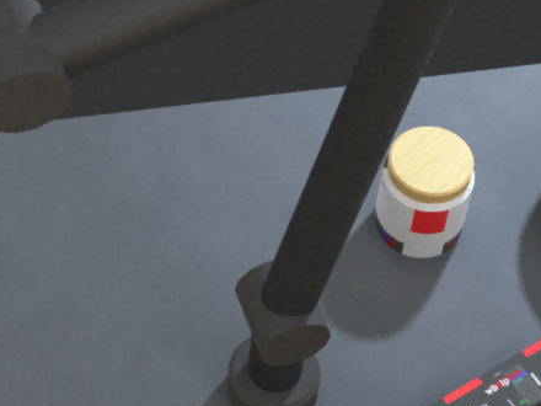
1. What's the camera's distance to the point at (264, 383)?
1.67 metres.
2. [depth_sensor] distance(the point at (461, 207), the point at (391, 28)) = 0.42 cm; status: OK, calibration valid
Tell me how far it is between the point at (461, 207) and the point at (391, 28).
0.42 cm can't be right. It looks like about 0.42 metres.
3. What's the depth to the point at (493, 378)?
1.7 metres.
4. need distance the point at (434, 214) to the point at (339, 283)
0.1 metres.
